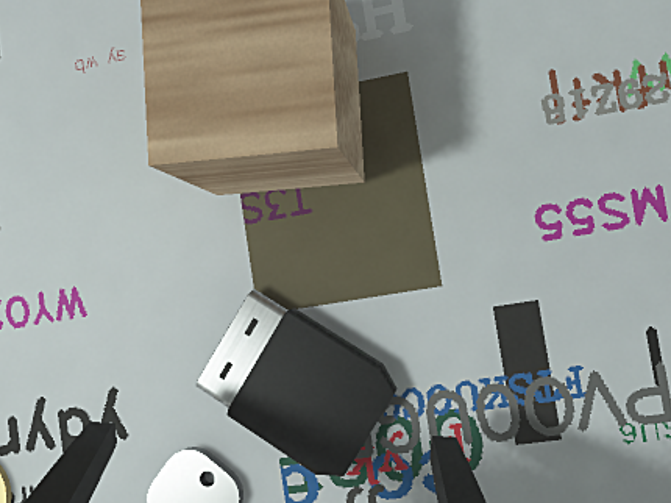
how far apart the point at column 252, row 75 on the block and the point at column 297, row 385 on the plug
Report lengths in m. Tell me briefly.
roughly 0.071 m
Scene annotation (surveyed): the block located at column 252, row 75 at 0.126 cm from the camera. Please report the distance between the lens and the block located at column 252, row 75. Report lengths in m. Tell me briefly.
0.126 cm can't be right. It looks like about 0.126 m.
